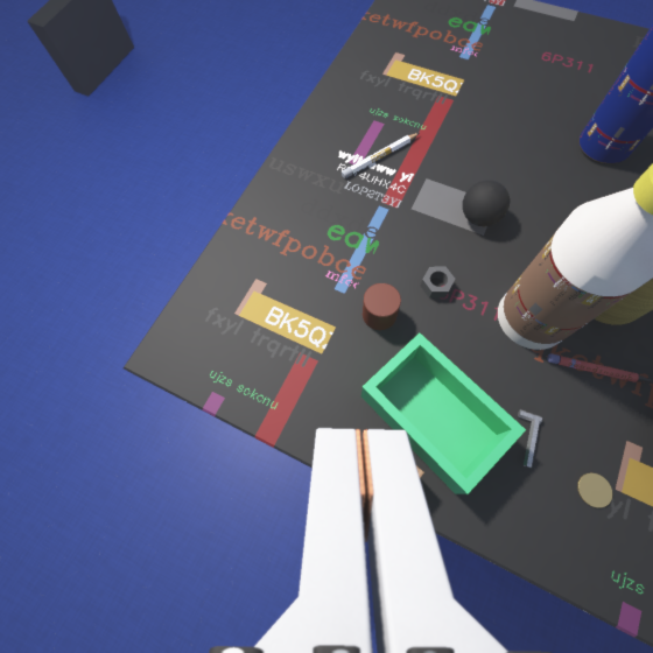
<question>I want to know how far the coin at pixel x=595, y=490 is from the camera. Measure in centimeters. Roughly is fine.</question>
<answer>32 cm</answer>
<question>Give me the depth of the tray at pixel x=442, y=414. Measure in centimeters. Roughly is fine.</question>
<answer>35 cm</answer>
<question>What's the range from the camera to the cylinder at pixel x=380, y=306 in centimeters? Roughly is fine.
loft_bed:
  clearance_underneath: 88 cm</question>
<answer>35 cm</answer>
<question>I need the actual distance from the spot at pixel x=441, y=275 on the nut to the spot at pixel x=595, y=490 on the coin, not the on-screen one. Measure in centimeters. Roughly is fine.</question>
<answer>21 cm</answer>
